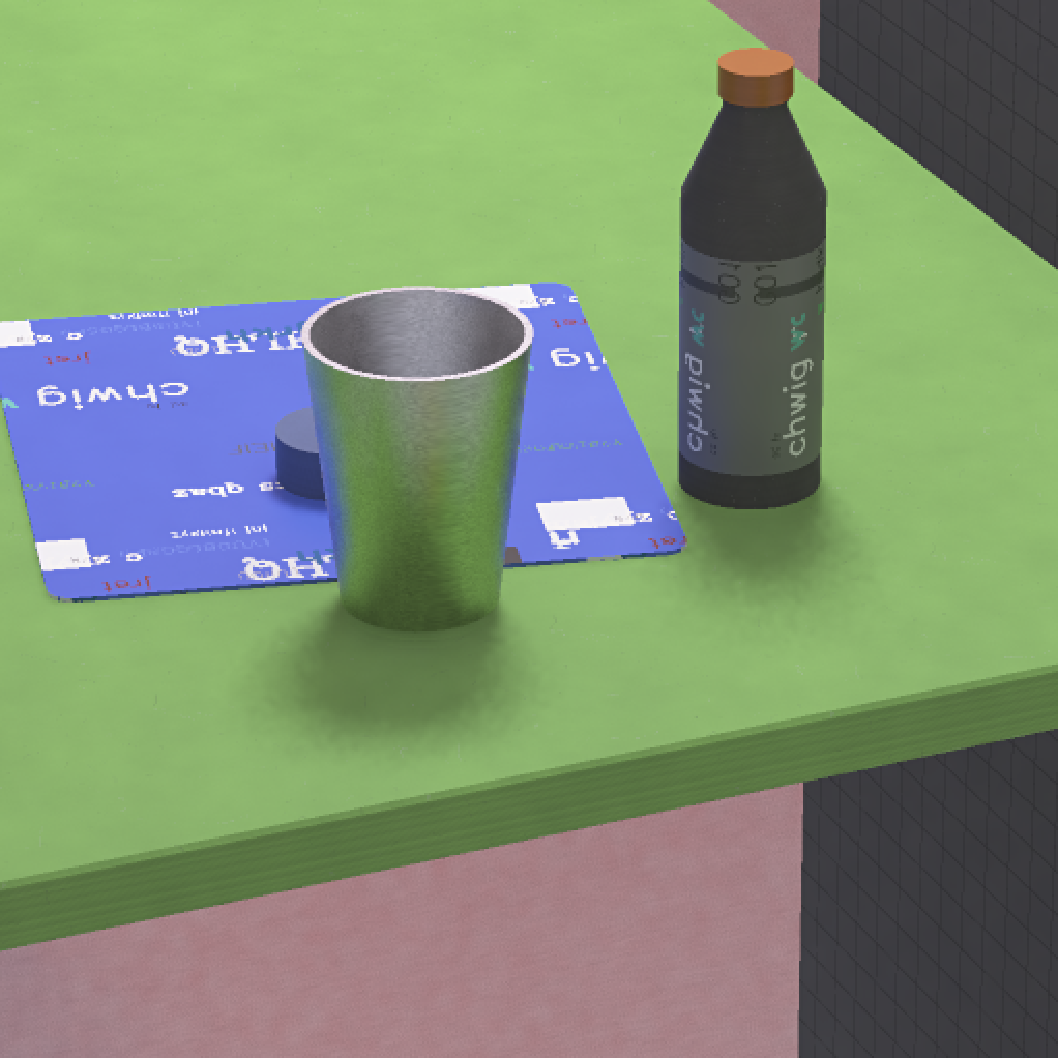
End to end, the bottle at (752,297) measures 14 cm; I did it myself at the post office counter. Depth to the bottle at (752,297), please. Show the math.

True size ≈ 14.0 cm (your figure)
Edge pixels: (749, 508), (754, 48)
Size in pixels = √((754 - 749)² + (508 - 48)²) = 460 px
Focal length ≈ 6050 px
Depth = focal length × true size / size in pixels = 6050 × 14.0 / 460 = 184.1 cm
